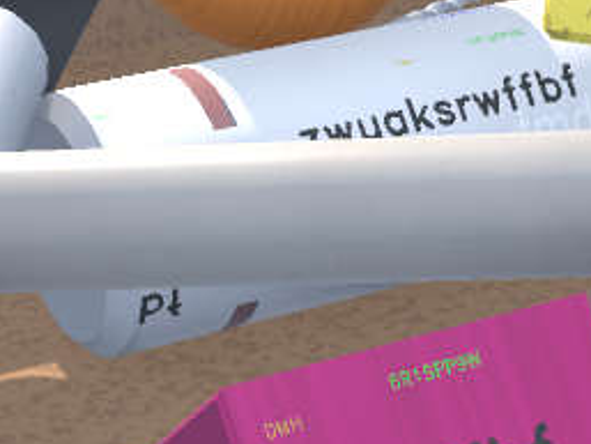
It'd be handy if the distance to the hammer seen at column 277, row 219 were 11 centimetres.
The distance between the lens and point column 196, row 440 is 28.6 centimetres.
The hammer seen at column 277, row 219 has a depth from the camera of 41.9 centimetres.
